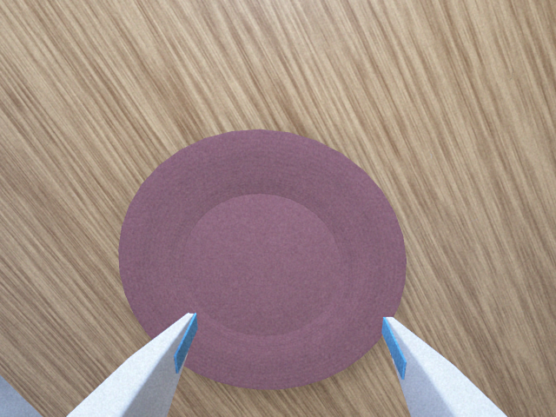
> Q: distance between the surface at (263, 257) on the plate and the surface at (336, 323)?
8.8cm
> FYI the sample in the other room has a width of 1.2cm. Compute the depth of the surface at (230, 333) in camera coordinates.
27.9cm
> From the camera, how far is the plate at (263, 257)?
25.7cm
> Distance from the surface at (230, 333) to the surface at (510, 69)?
30.4cm
